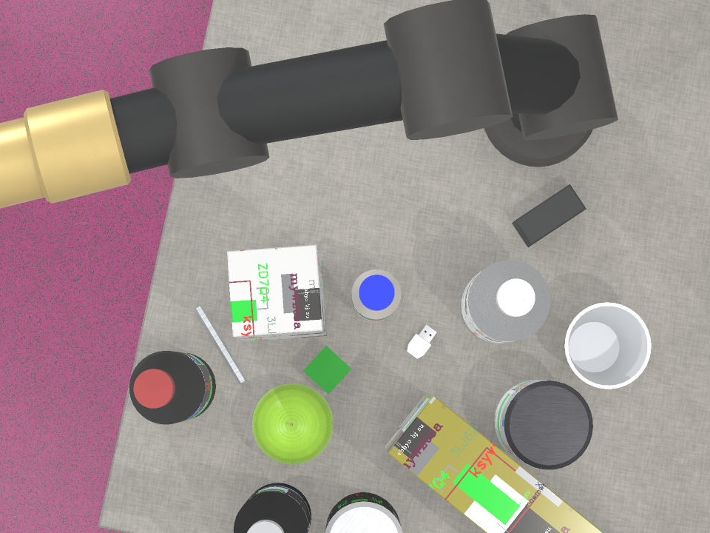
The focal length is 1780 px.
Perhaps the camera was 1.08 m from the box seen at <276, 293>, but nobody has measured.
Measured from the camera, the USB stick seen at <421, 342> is 1.59 m away.
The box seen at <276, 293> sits 1.38 m from the camera.
